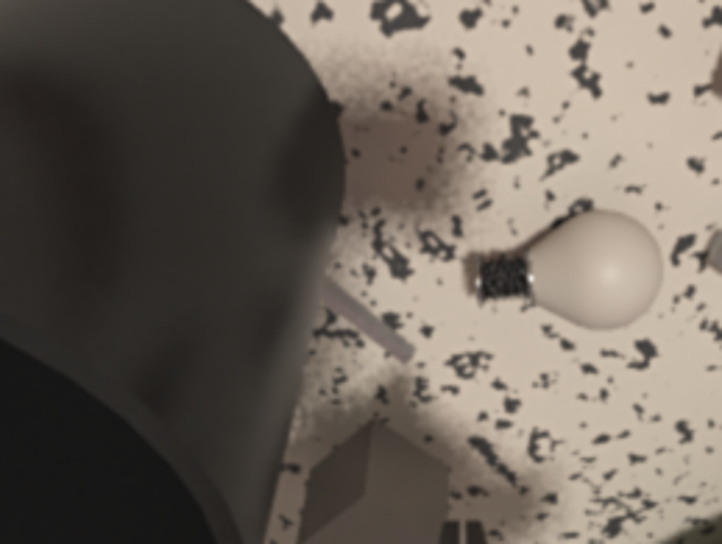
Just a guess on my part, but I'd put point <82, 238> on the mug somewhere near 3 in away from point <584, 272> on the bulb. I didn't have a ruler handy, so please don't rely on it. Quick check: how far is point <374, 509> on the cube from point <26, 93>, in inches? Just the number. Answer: 5
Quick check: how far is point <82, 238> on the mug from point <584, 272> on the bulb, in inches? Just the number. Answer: 4
